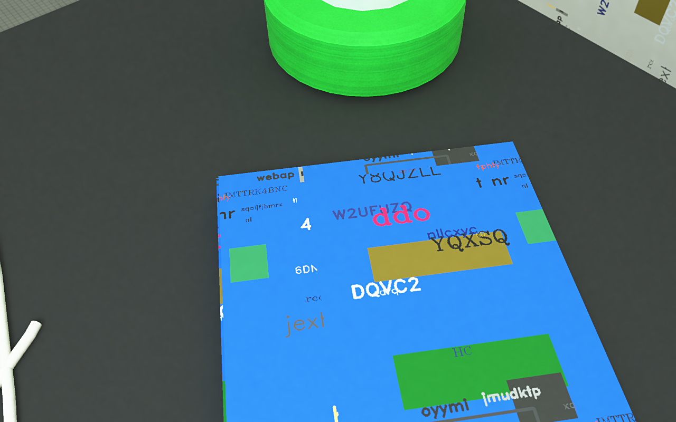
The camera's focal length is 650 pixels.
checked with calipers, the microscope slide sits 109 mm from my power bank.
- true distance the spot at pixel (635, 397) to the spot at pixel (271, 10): 208 mm.
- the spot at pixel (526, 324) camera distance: 209 mm.
